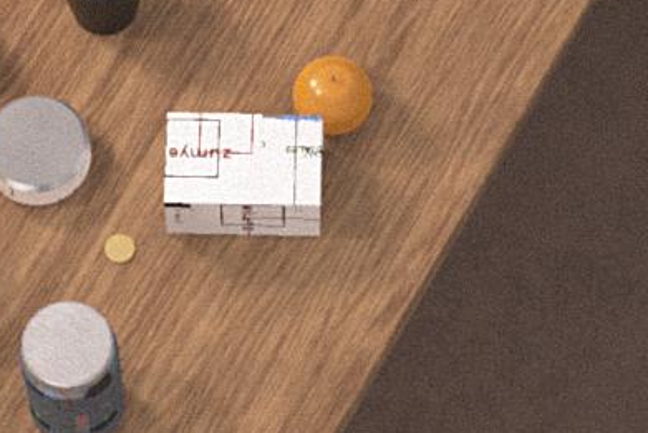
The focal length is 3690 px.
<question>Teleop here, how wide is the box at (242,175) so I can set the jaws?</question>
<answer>I'd say 0.4 feet.</answer>
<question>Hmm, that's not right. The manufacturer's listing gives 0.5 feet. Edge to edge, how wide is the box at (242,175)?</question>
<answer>0.5 feet wide.</answer>
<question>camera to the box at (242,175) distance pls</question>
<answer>The camera is 12 feet from the box at (242,175).</answer>
